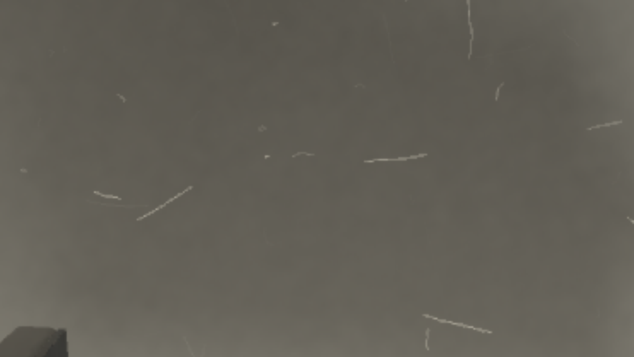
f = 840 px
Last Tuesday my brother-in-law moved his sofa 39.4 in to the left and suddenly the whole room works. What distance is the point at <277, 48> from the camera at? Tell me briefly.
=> 6.8 in or so.
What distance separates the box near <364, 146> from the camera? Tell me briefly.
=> Maybe 6.5 in.
